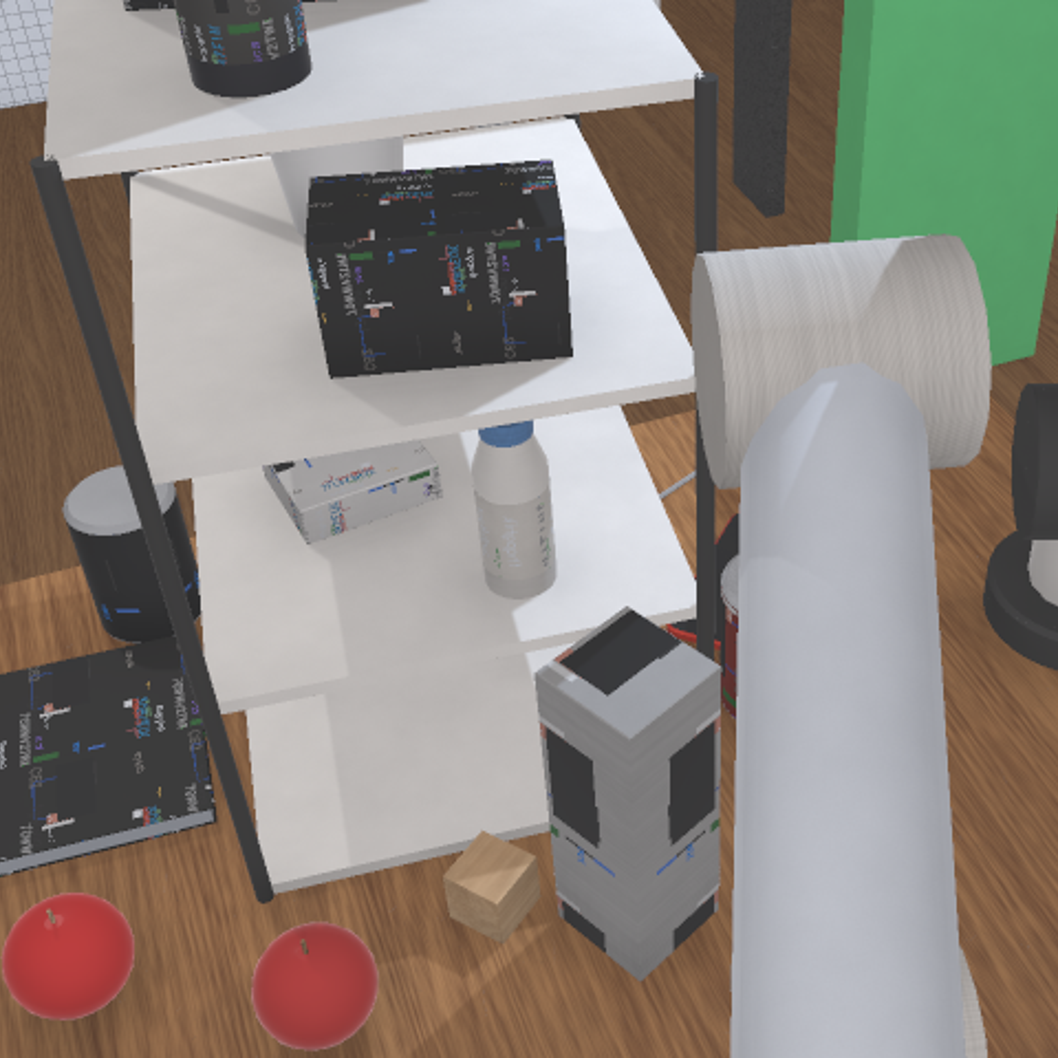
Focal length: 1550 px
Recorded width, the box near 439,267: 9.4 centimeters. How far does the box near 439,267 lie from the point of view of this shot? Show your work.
Actual size ≈ 9.4 cm (as stated)
Edges: (311, 278), (564, 259)
Size in pixels = √((564 - 311)² + (278 - 259)²) = 254 px
Distance from the camera = focal length · actual size / size in pixels = 1550 · 9.4 / 254 = 57.4 cm
